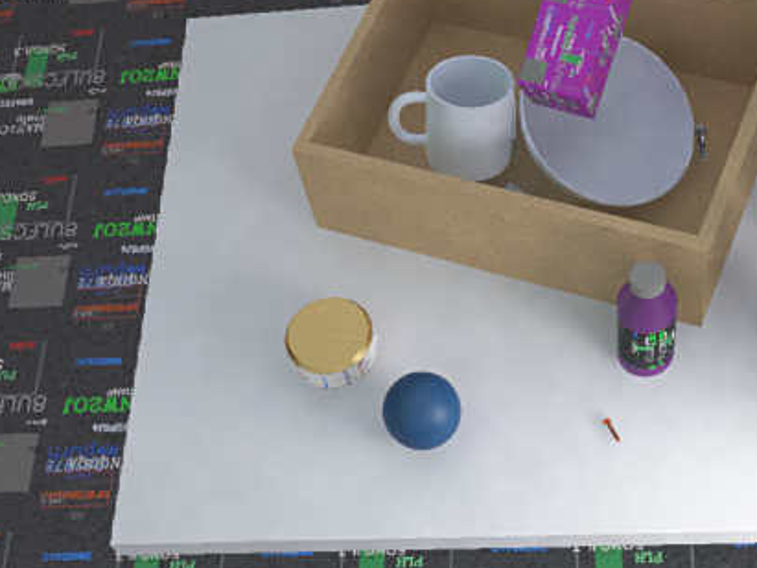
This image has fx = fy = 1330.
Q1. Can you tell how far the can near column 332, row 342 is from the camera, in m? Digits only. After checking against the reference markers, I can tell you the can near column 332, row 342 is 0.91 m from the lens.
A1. 0.91

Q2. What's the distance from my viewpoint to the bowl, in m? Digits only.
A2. 0.97

